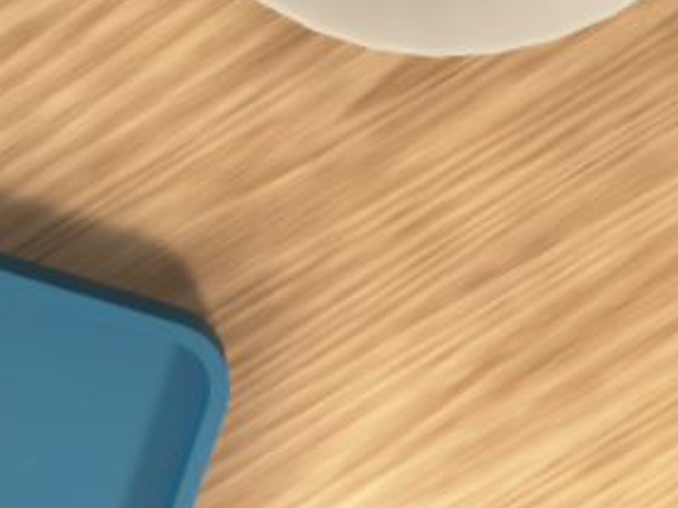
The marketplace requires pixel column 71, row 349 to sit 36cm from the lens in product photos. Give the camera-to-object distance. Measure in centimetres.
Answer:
32.3
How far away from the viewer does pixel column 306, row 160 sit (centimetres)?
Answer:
32.5
